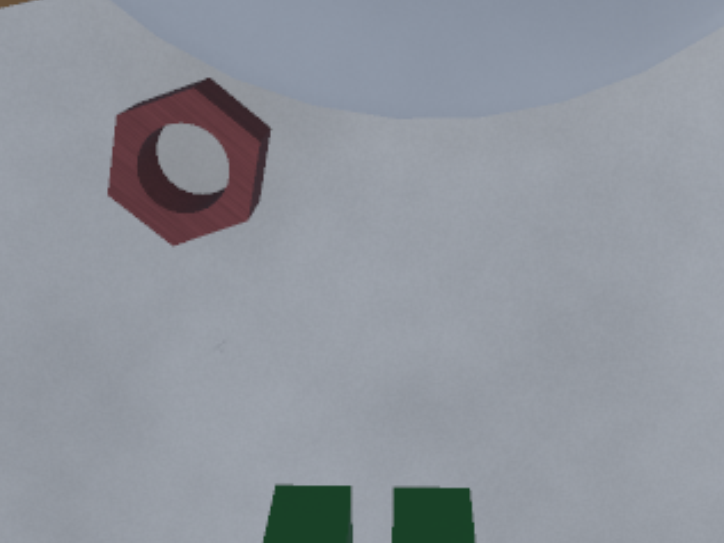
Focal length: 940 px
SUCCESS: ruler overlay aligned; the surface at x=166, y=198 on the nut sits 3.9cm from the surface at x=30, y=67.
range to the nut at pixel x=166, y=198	19cm.
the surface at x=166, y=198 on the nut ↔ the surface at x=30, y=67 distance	3.9cm.
